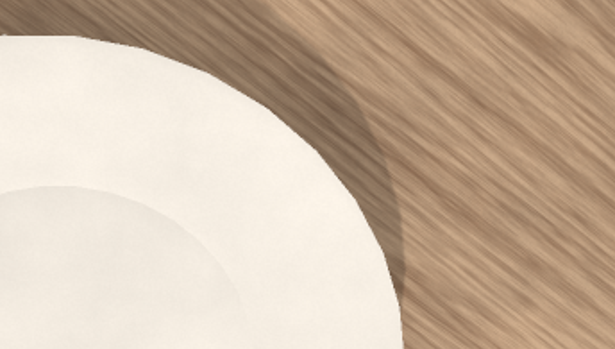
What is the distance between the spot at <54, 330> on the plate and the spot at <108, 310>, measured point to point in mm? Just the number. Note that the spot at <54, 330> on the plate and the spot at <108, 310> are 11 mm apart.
11
